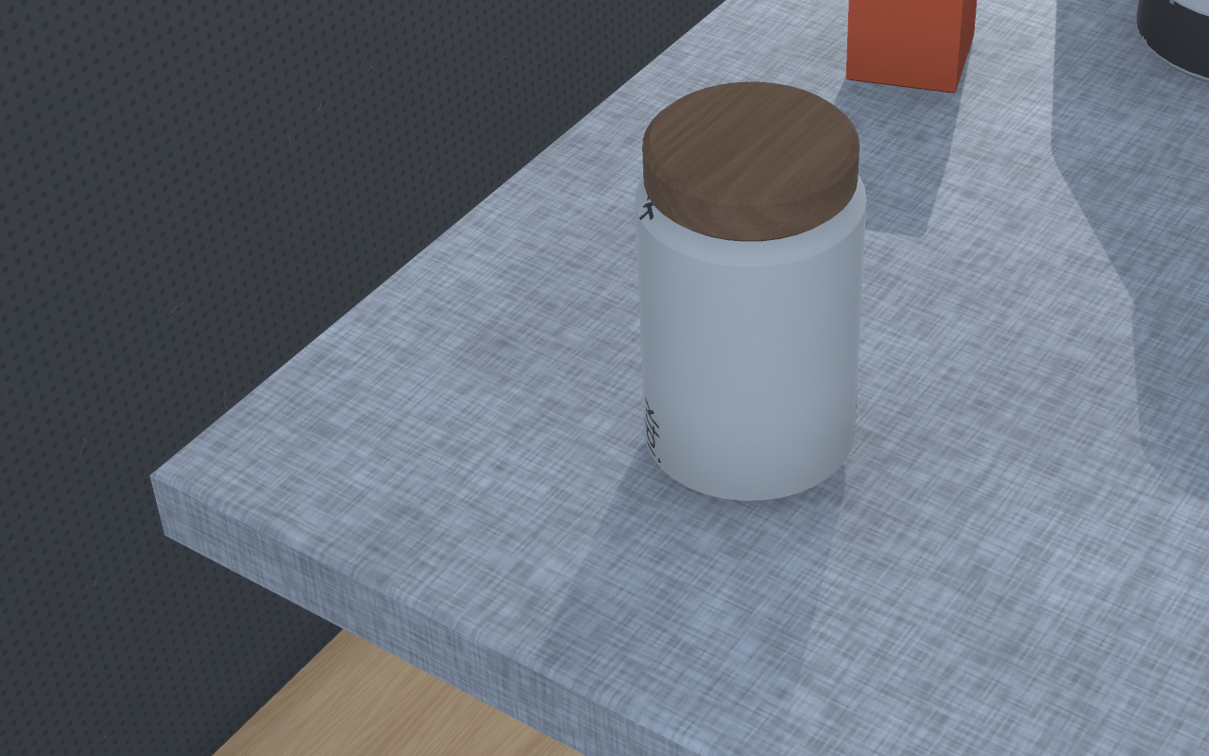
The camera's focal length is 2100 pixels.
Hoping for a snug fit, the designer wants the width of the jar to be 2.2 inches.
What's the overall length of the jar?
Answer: 4.8 inches
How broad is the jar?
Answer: 2.5 inches
